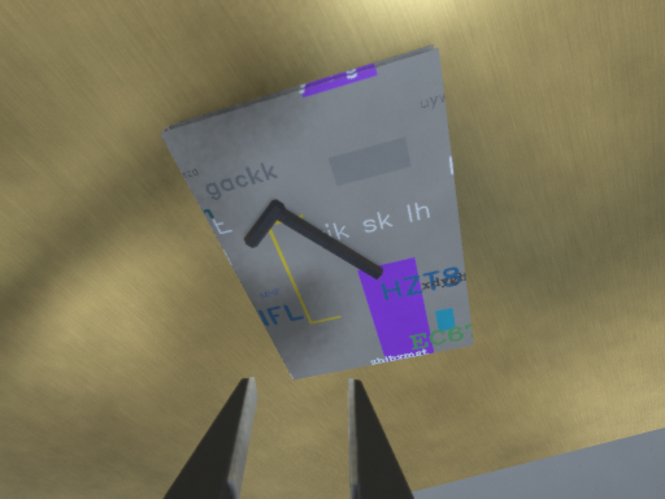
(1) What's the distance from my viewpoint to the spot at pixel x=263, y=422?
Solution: 30.9 centimeters
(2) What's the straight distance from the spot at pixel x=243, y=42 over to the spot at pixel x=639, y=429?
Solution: 39.7 centimeters
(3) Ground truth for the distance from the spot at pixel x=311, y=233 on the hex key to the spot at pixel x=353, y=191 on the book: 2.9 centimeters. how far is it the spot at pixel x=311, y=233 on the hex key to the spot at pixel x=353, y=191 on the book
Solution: 2.9 centimeters
